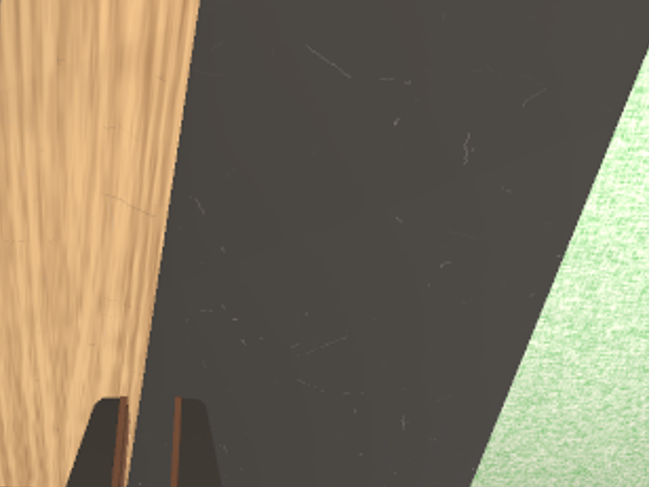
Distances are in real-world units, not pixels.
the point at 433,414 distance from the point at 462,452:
1.7 inches.
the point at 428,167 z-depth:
10.8 inches.
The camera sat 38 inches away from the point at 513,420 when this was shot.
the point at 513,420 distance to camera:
38 inches.
